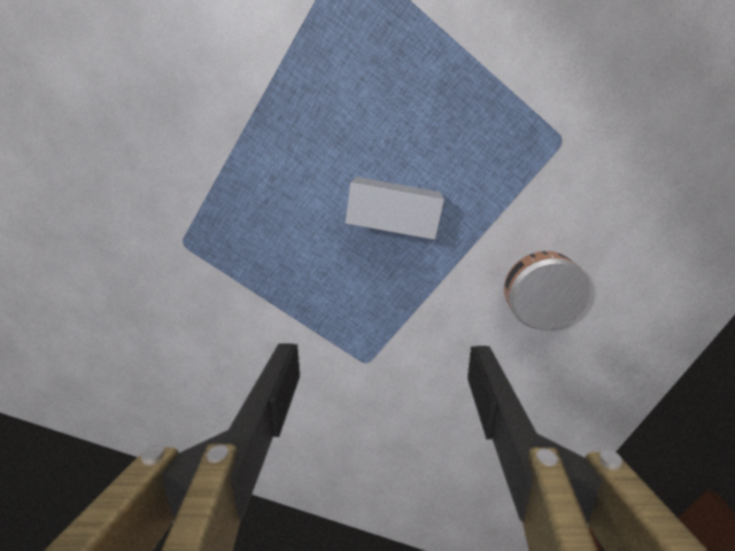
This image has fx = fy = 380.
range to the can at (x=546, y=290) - 15.6 inches
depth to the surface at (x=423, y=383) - 19.6 inches
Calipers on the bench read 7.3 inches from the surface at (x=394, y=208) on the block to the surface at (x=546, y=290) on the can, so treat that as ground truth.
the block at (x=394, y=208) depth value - 14.6 inches
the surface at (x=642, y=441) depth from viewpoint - 49.3 inches
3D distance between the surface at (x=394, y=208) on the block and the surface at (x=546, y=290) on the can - 7.3 inches
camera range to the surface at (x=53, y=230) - 18.4 inches
